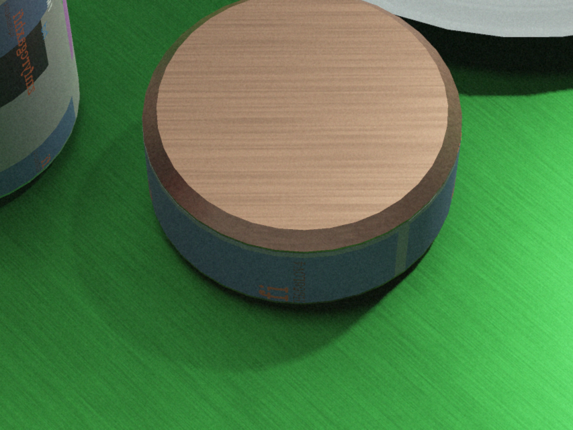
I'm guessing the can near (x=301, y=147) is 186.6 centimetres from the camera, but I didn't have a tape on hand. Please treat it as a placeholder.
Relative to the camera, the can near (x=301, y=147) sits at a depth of 49.1 centimetres.
